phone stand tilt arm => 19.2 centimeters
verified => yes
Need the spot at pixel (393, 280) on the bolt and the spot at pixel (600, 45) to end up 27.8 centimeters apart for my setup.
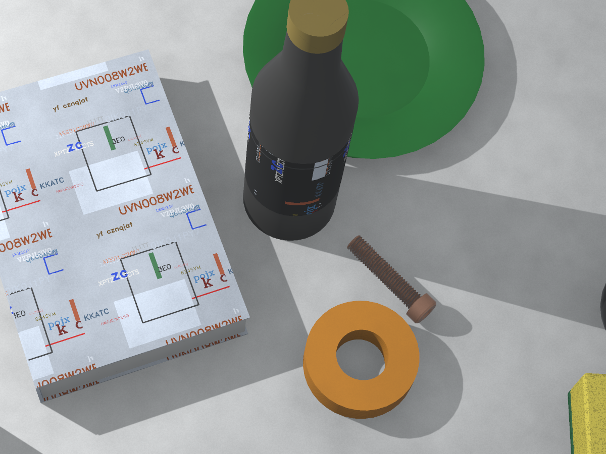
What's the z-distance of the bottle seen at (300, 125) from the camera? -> 78.1 centimeters.
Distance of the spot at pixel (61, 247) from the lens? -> 87.3 centimeters.
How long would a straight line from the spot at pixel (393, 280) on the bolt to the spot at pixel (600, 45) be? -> 23.6 centimeters.
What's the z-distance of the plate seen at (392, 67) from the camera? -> 96.9 centimeters.
